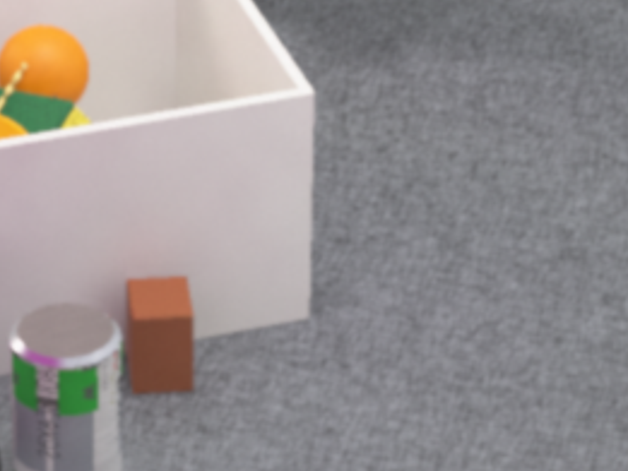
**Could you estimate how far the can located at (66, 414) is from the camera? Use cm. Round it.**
260

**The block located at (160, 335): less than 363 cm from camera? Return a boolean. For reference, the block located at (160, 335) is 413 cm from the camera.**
false

